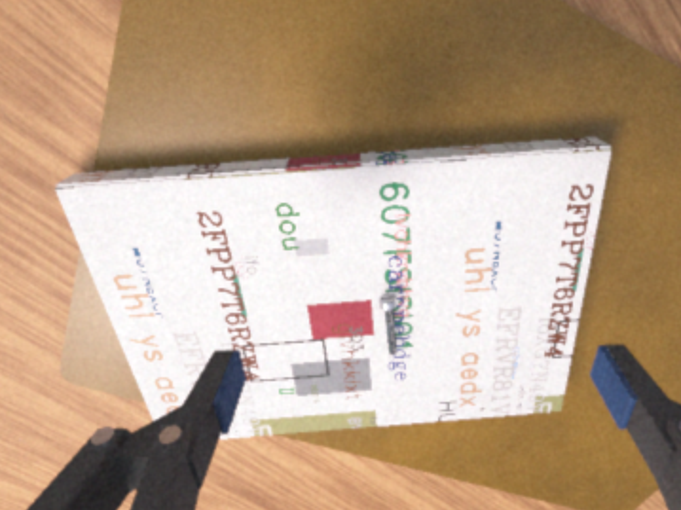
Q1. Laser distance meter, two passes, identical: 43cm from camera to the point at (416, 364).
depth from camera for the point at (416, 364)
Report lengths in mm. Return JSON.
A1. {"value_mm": 430}

